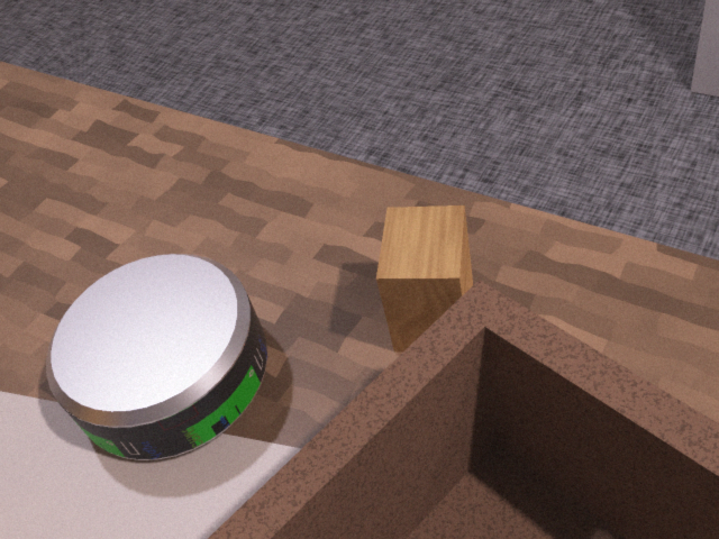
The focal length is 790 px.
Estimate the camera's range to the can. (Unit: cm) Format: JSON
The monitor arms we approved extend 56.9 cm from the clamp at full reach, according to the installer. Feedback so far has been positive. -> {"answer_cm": 30.5}
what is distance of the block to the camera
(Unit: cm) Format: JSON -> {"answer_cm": 29.4}
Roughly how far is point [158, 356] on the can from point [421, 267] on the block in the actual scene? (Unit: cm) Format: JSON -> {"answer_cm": 10.7}
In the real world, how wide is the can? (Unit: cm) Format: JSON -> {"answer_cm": 8}
